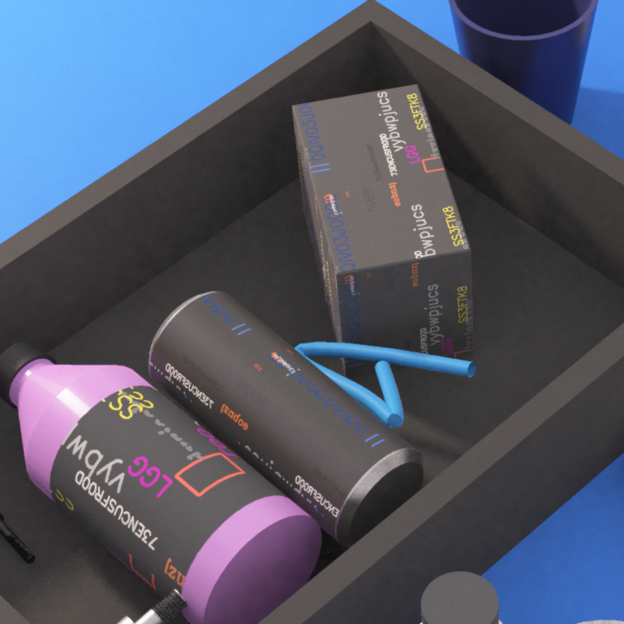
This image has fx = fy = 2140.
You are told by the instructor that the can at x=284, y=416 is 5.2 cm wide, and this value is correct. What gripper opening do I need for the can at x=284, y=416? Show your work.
Real span = 5.2 cm (from the question)
Answer: 5.2 cm
